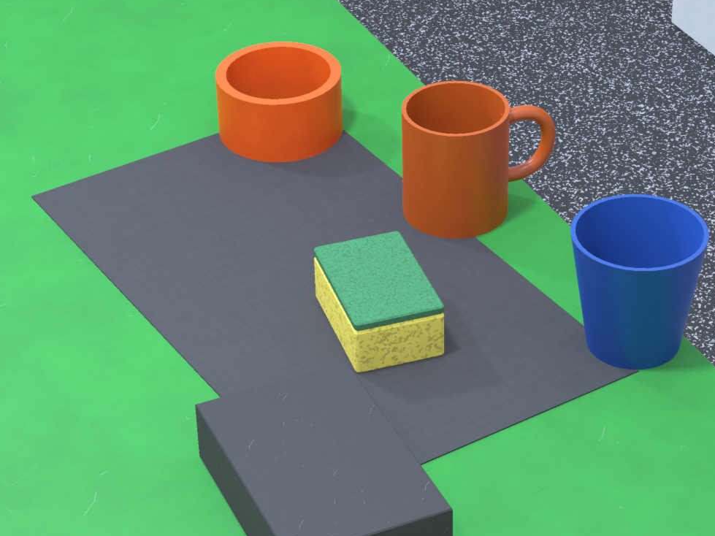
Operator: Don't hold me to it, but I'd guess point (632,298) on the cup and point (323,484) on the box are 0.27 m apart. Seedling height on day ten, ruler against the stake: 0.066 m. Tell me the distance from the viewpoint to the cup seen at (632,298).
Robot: 1.33 m
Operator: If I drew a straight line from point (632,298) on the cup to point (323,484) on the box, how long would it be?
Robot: 0.23 m
